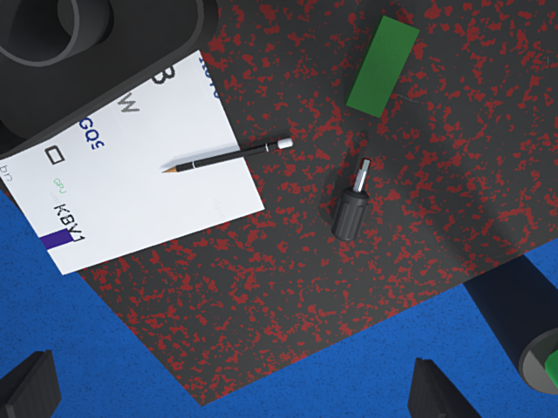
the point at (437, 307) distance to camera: 1.449 m
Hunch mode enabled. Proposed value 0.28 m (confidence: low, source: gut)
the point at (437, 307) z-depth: 1.449 m
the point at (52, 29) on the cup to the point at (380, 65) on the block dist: 0.263 m
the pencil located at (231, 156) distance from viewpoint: 0.397 m
